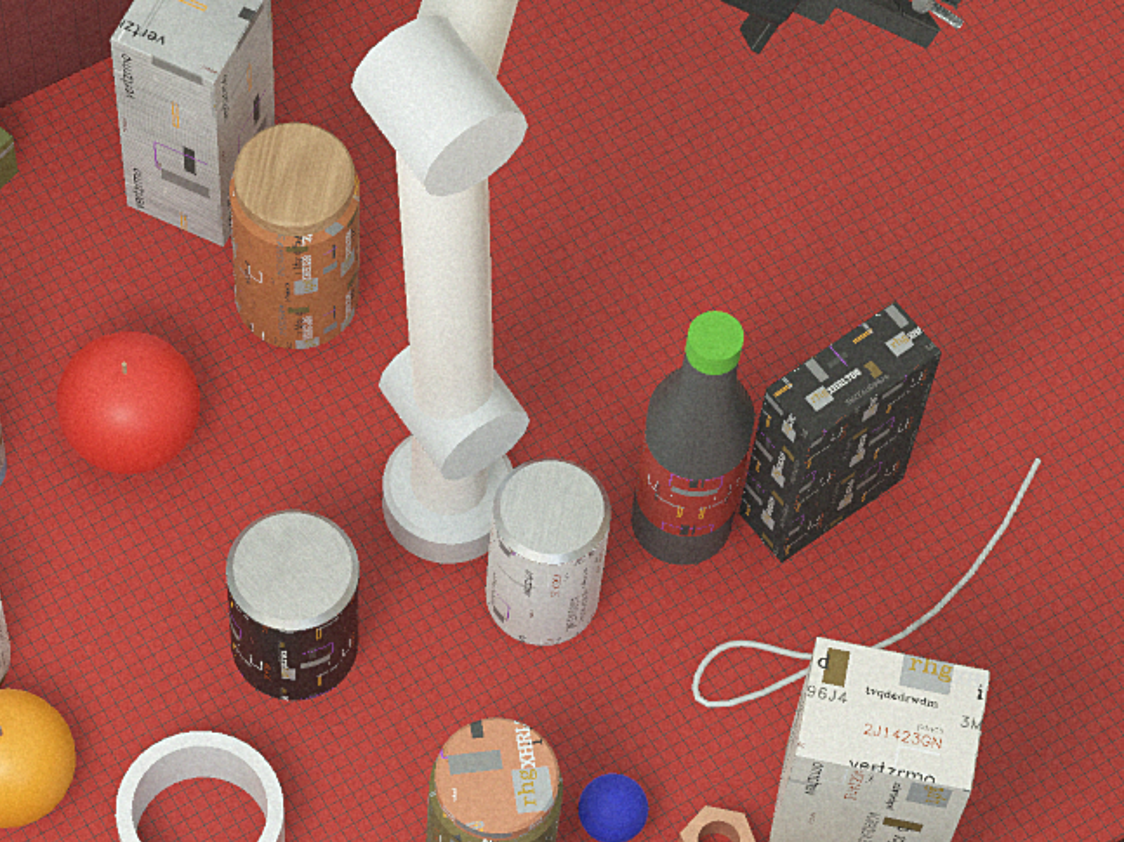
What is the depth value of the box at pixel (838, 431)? 2.11 metres.
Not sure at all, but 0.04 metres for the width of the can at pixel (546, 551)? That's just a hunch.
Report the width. 0.06 metres.
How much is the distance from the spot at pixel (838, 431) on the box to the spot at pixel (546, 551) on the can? 0.18 metres.
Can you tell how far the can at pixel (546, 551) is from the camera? 2.11 metres.
